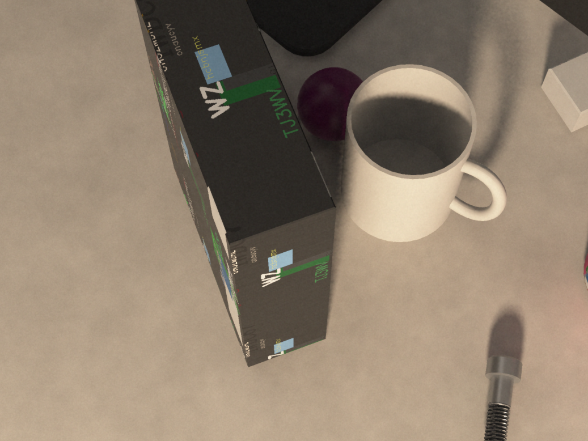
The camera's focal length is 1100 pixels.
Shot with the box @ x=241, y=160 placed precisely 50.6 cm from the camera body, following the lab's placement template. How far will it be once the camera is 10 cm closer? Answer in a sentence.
That would be 40.6 cm.
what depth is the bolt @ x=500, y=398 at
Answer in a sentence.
The camera sees the bolt @ x=500, y=398 at a depth of 65.2 cm.
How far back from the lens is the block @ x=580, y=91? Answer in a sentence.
The z-distance from the camera to the block @ x=580, y=91 is 72.1 cm.
